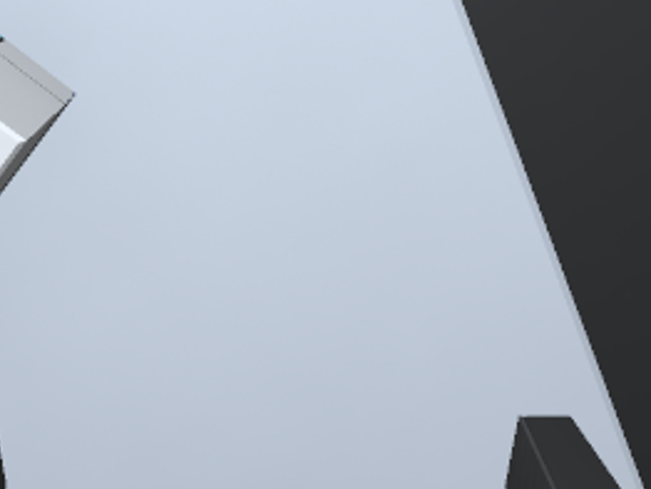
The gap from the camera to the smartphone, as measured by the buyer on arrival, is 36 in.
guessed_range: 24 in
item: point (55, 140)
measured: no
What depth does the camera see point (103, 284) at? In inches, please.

7.1 in

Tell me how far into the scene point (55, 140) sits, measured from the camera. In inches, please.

6.5 in

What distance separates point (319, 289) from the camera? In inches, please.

7.3 in

